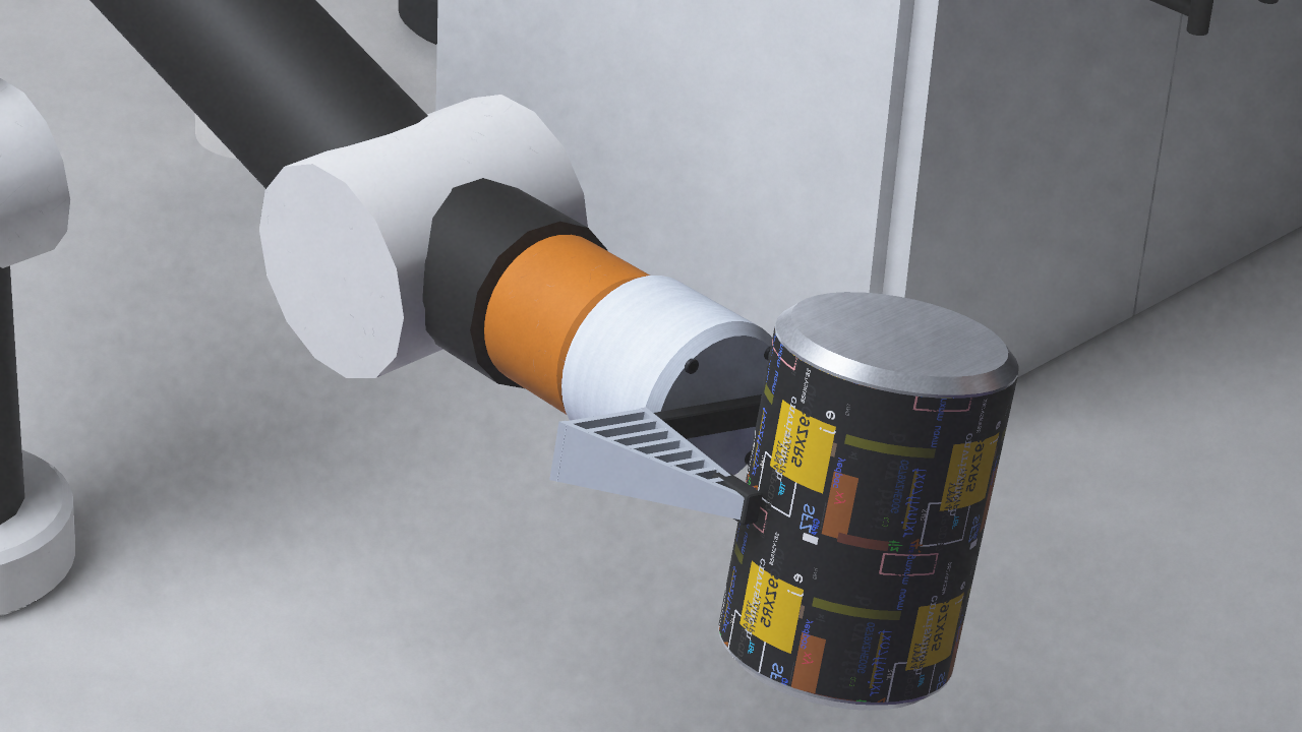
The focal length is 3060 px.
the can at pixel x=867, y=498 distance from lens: 89.3 cm
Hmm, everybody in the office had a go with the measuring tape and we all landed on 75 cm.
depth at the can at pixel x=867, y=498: 75 cm
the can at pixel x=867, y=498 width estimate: 6.1 cm
